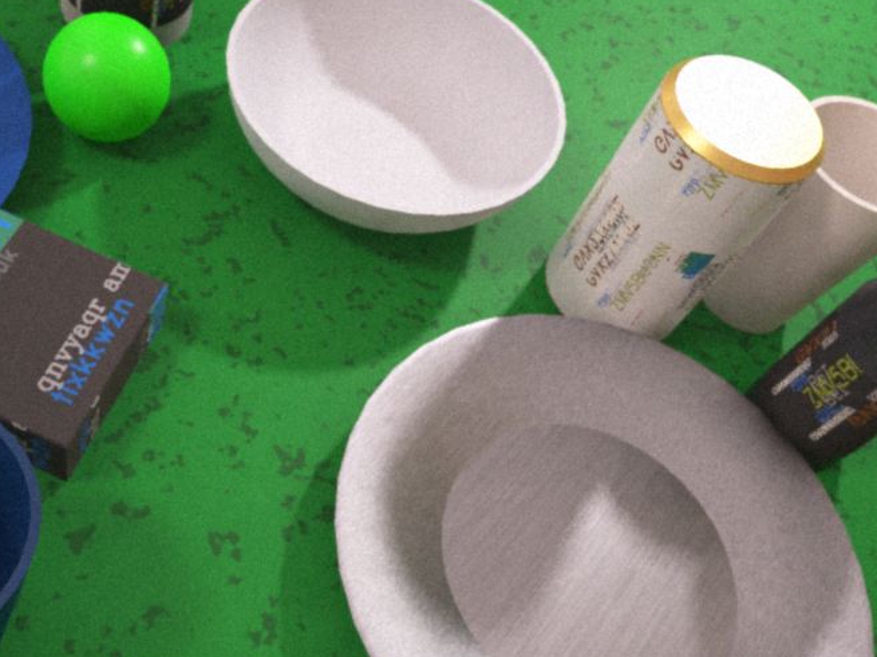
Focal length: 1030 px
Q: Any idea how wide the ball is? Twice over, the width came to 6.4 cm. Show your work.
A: Real size = 6.4 cm (as stated)
No estimate is needed, so the answer is 6.4 cm.
